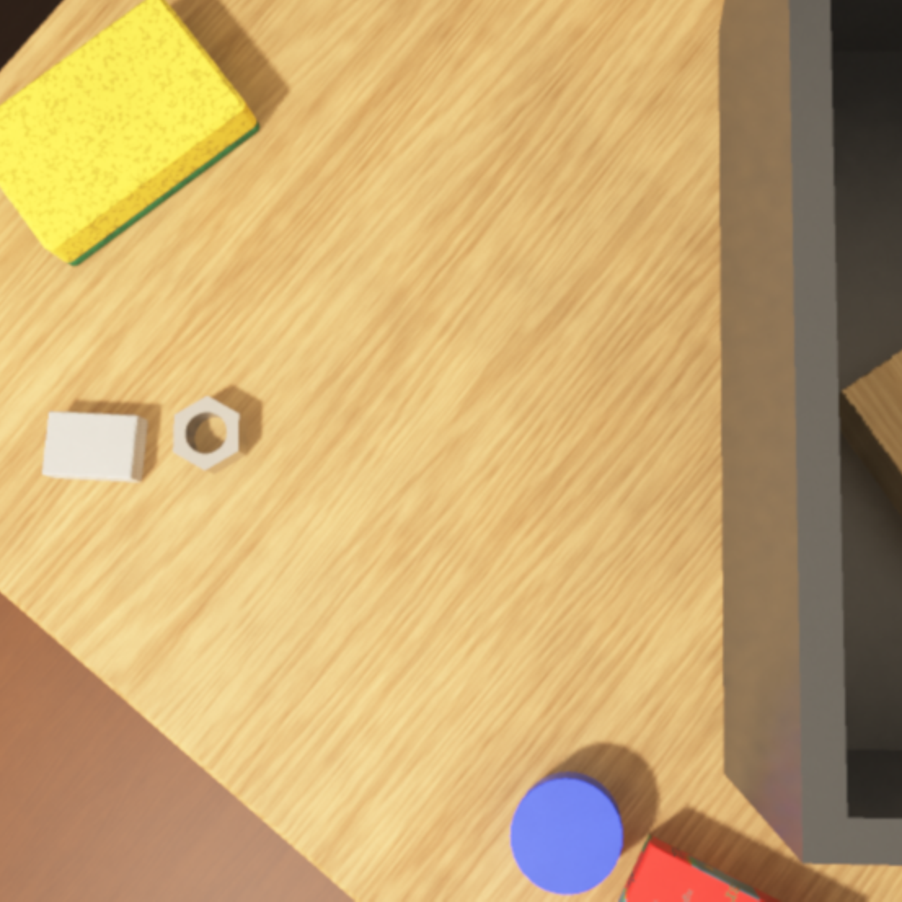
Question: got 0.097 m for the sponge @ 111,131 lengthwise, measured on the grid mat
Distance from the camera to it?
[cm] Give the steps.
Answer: Actual span = 9.7 cm (your figure)
Edge pixels: (13, 204), (209, 59)
Apparent span = sqrt((209 - 13)**2 + (204 - 59)**2) = 244 px
Focal length ~ 1390 px
Distance = focal length * actual span / apparent span = 1390 * 9.7 / 244 = 55.3 cm
